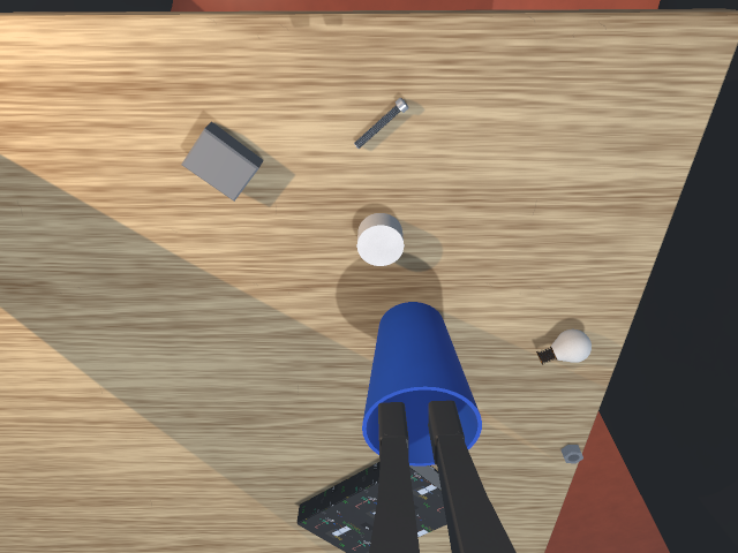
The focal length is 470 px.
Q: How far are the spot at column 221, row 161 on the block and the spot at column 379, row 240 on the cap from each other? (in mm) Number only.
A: 126
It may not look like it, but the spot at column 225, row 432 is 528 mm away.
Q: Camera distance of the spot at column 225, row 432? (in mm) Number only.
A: 528
